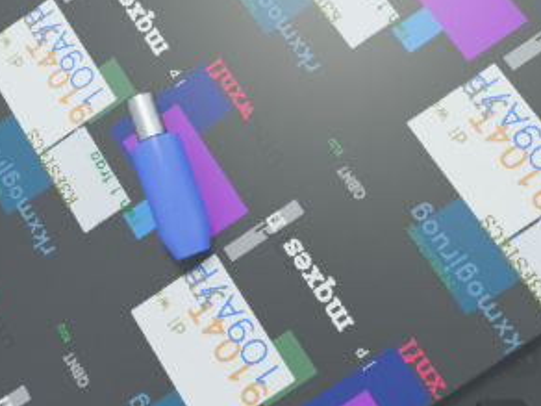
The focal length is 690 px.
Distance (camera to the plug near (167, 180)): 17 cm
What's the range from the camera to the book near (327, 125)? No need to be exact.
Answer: 18 cm
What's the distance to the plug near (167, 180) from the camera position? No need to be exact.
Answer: 17 cm
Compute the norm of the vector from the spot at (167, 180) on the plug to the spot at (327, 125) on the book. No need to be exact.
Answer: 4 cm
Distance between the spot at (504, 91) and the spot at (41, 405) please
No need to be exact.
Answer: 14 cm
